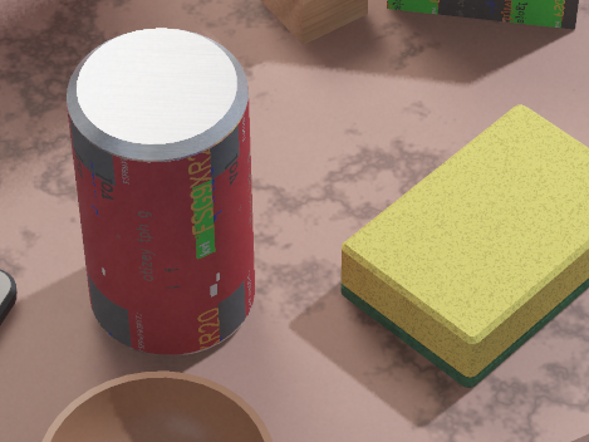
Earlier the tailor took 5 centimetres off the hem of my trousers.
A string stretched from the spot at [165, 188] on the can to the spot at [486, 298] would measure 14 centimetres.
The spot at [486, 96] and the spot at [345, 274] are 13 centimetres apart.
